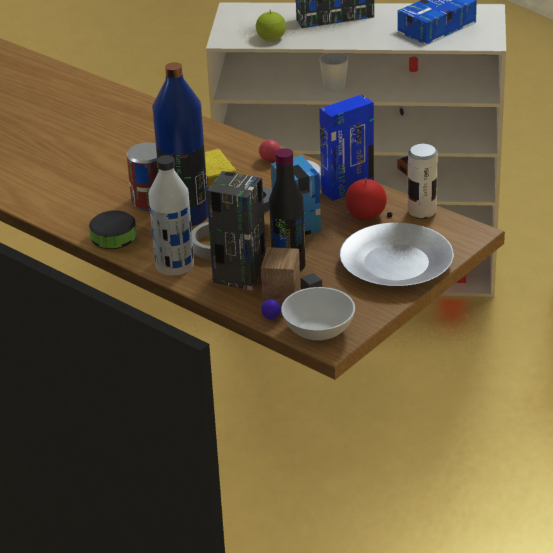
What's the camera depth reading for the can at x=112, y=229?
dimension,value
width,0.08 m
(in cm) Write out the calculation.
Actual span ~ 8.0 cm (your figure)
Endpoints: (90, 229), (136, 229)
Span in the image = 136 - 90 = 46 px
Focal length ~ 1630 px
Depth = focal length * actual span / span in the image = 1630 * 8.0 / 46 = 283.5 cm
